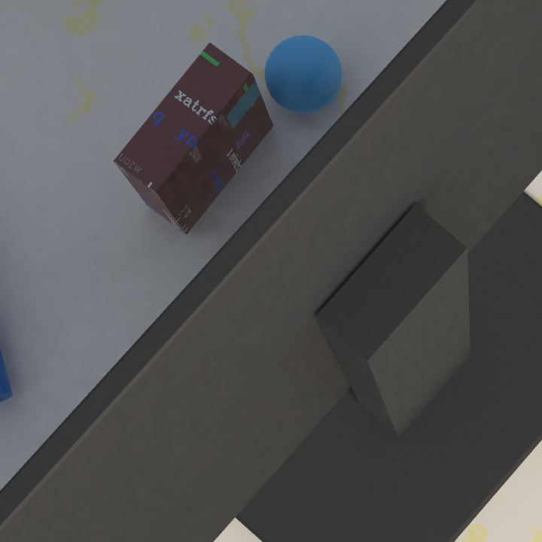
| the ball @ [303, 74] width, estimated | 0.04 m |
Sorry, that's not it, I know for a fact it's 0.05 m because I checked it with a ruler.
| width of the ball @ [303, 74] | 0.05 m |
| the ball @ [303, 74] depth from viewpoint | 1.23 m |
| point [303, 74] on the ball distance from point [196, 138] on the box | 0.11 m |
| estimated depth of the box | 1.15 m |
